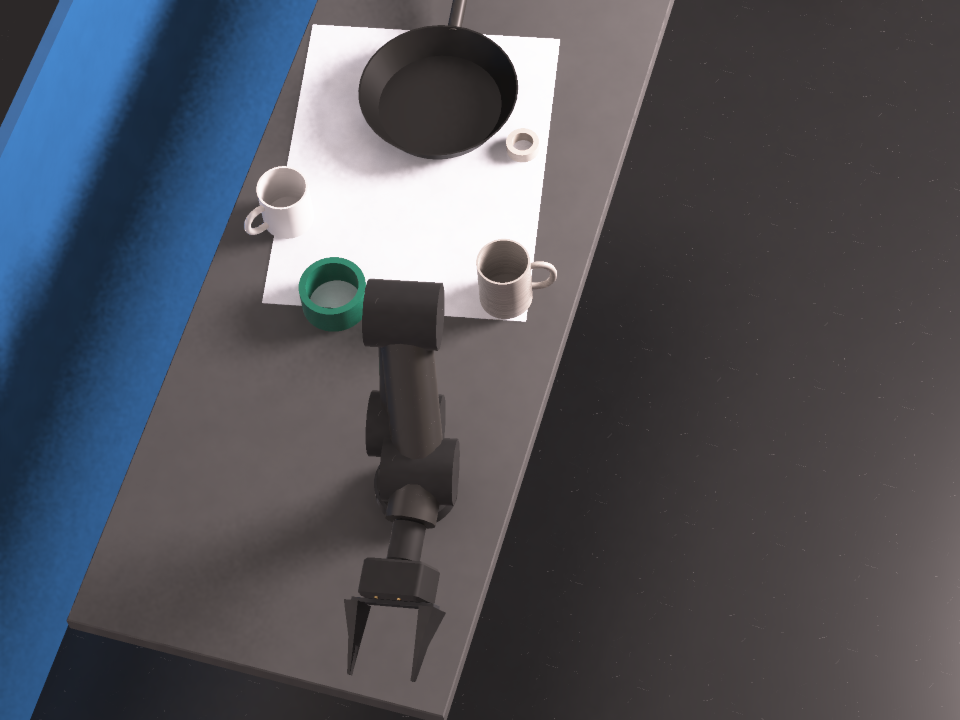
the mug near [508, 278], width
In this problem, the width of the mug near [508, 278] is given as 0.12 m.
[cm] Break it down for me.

True span = 12.0 cm (given)
Answer: 12.0 cm
